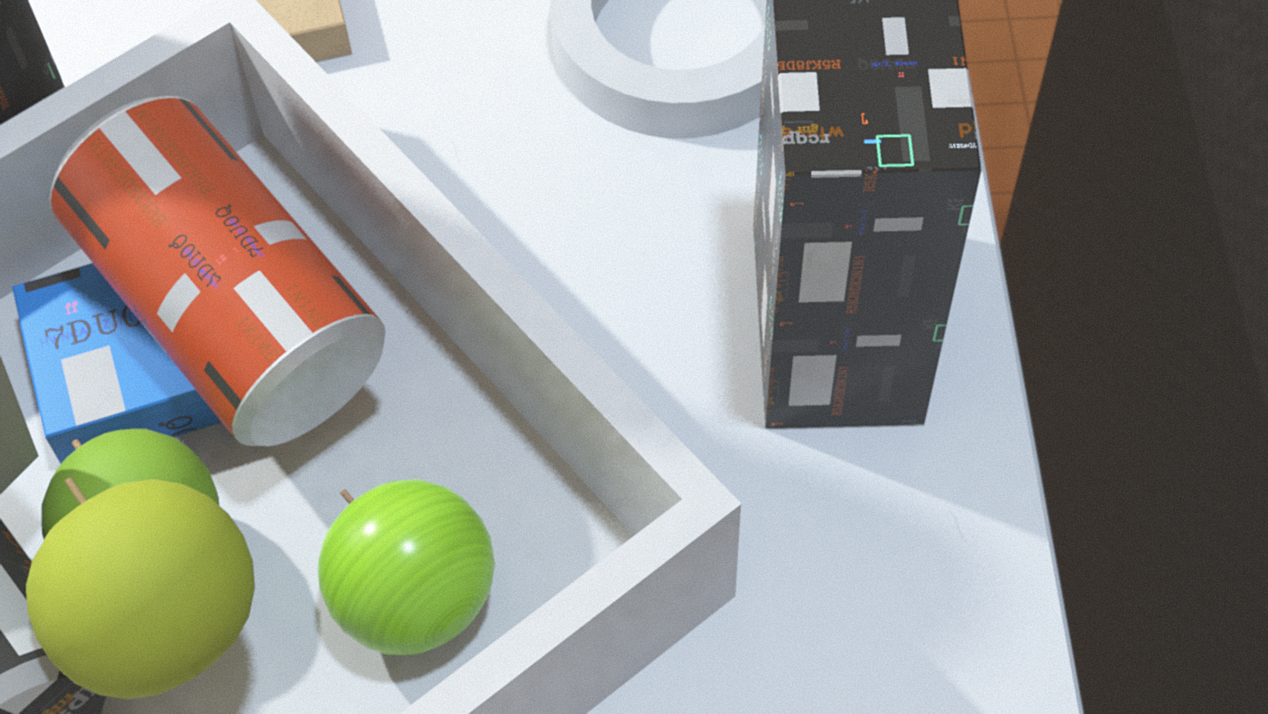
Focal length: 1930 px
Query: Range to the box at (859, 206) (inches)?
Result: I'd estimate 24.2 inches.
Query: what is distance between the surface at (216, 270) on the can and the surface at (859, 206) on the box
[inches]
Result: Estimated: 8.8 inches.
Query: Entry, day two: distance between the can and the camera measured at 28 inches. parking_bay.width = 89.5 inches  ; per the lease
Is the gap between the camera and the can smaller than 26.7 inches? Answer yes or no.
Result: no
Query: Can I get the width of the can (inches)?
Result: 2.7 inches
